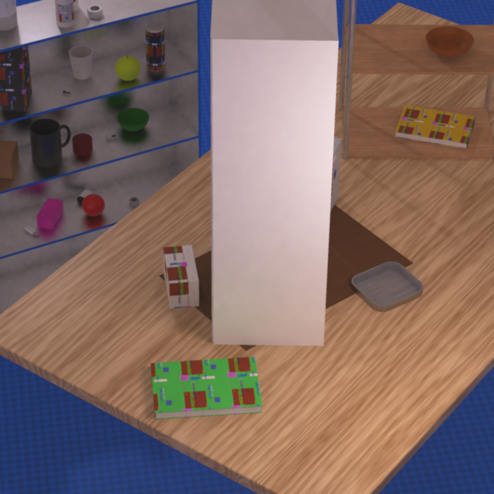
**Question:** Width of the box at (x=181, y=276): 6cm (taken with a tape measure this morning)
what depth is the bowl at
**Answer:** Approx. 353cm

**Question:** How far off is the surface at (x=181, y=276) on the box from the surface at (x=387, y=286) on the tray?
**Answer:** Approx. 39cm

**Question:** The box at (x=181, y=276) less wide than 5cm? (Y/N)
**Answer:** N

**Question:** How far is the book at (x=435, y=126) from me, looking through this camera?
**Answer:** Approx. 364cm

